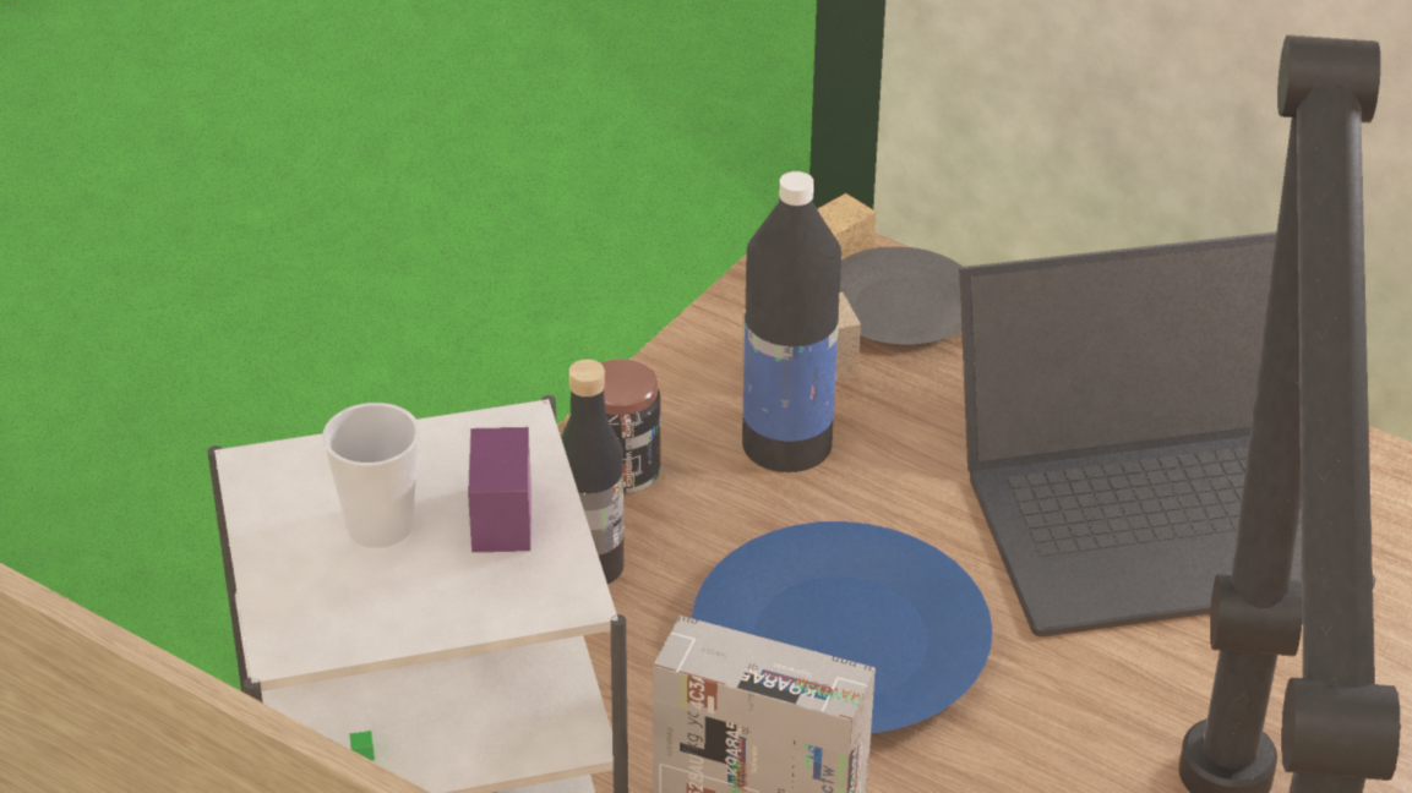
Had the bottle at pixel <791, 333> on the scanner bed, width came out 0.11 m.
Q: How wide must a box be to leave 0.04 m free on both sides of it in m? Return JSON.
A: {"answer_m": 0.19}
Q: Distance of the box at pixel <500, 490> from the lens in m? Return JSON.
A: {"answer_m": 2.49}
